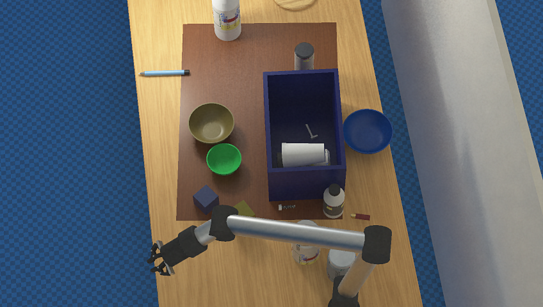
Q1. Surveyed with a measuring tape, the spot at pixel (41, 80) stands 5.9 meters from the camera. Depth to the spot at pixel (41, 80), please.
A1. 5.9 meters

